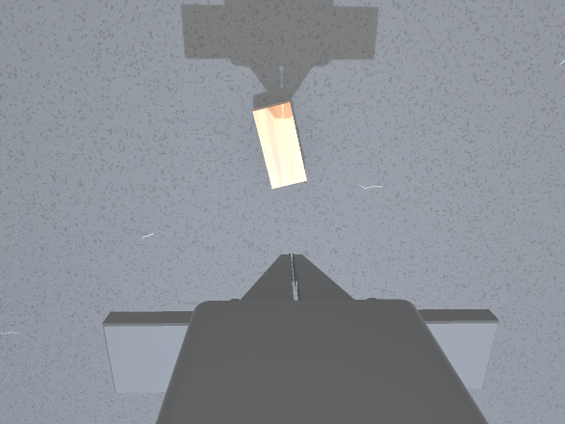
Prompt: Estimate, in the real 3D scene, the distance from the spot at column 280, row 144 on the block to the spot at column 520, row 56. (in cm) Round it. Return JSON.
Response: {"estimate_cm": 15}

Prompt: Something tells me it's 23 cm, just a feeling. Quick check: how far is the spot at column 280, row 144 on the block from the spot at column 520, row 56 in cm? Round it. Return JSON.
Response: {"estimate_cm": 15}

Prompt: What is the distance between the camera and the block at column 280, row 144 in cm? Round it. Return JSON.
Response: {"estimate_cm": 22}

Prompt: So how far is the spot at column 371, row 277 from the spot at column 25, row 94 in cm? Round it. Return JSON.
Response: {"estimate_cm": 25}

